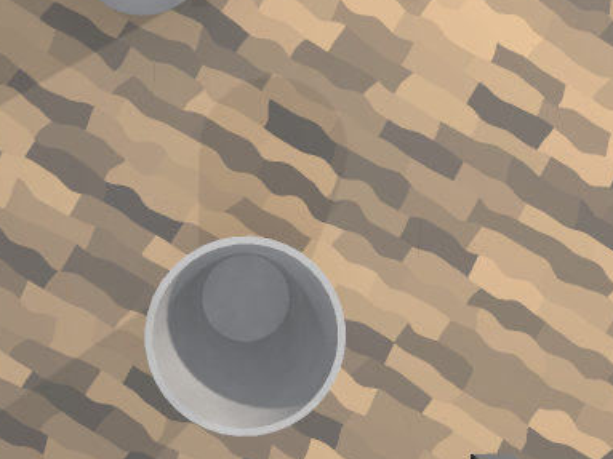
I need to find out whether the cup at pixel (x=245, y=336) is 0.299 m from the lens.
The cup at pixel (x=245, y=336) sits 0.335 m from the camera.
